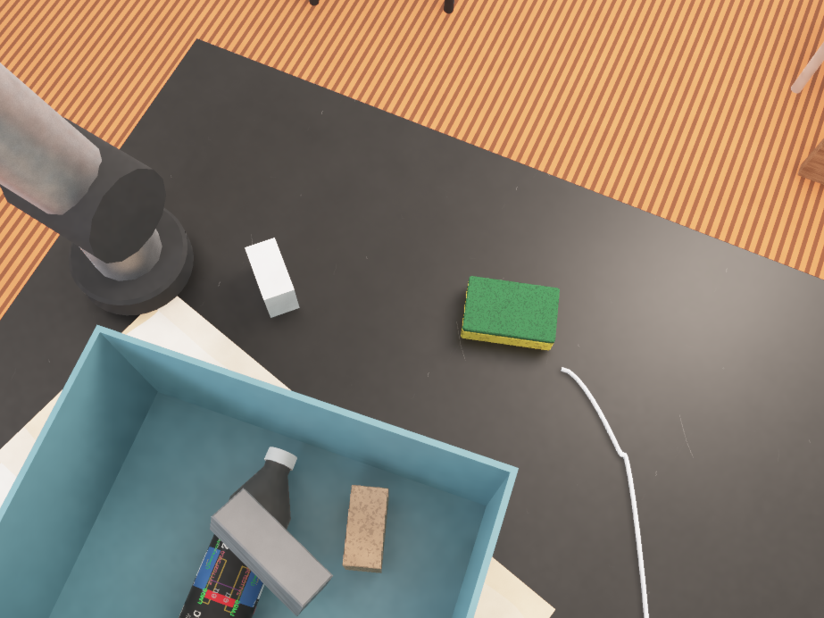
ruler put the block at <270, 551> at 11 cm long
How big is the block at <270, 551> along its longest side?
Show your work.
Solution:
Physical span = 11.0 cm (as stated)
Answer: 11.0 cm
